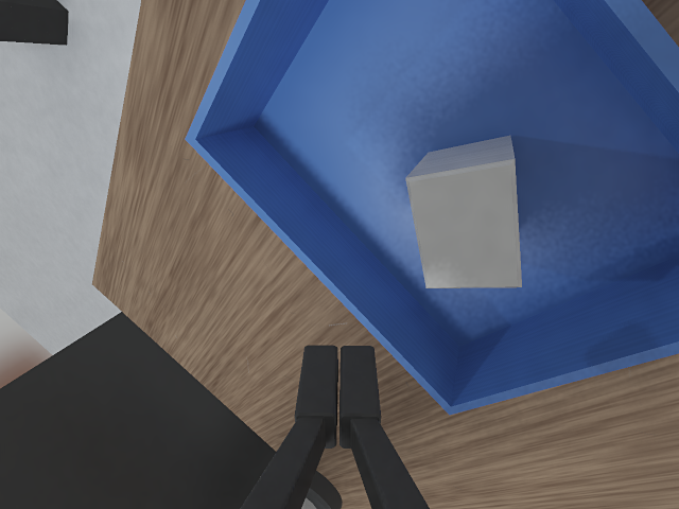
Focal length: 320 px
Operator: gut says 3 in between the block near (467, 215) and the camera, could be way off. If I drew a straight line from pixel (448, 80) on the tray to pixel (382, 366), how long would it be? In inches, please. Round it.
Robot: about 7 in
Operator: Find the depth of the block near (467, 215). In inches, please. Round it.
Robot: about 4 in
